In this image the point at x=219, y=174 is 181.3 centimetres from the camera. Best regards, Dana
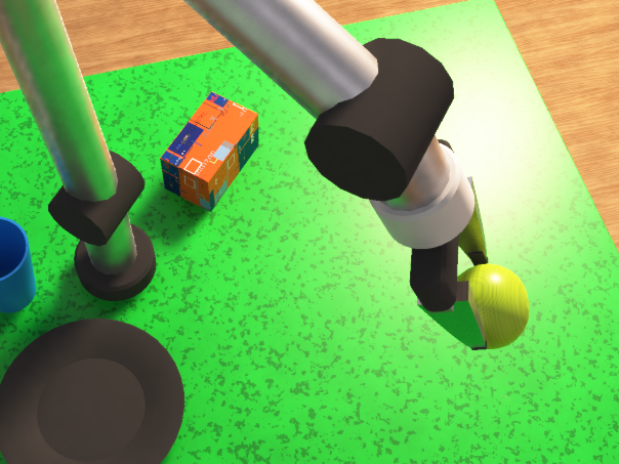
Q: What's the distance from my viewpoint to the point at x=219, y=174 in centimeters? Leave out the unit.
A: 181.3
